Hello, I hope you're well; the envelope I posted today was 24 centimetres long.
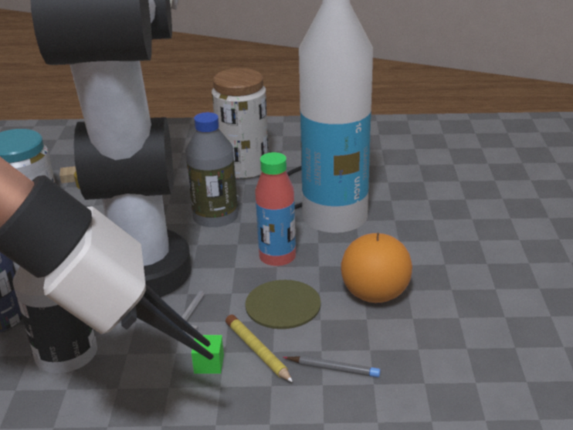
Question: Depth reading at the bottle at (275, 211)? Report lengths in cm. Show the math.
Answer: Actual size ~ 4.5 cm
Endpoints: (256, 209), (294, 208)
Size in the image = sqrt((294 - 256)**2 + (209 - 208)**2) = 38 px
Focal length ~ 790 px
Distance from the camera = focal length * actual size / size in the image = 790 * 4.5 / 38 = 93.6 cm
